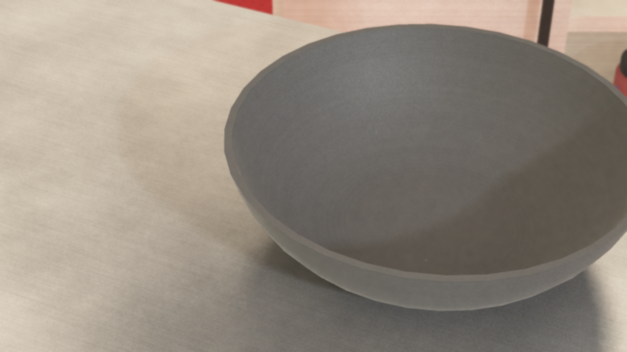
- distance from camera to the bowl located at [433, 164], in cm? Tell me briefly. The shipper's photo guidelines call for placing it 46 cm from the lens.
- 55.6 cm or so.
